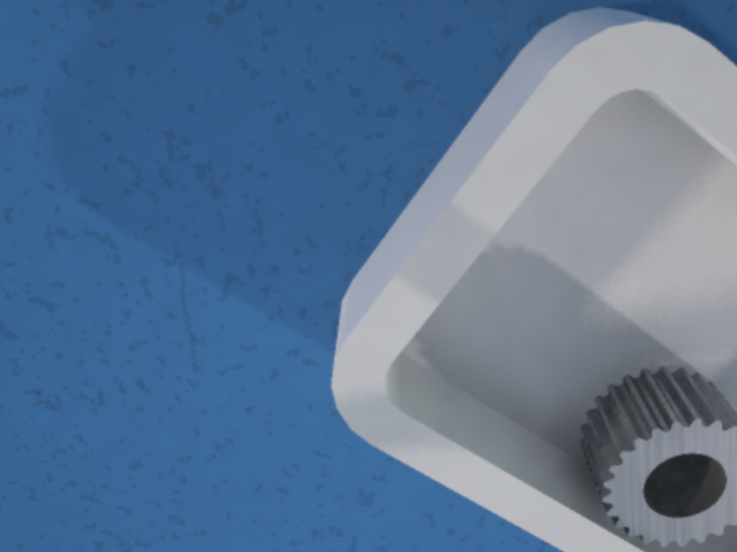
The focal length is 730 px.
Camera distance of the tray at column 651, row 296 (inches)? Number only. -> 4.9
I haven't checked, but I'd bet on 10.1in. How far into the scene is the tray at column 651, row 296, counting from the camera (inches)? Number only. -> 4.9
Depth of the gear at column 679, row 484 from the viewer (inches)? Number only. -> 5.1
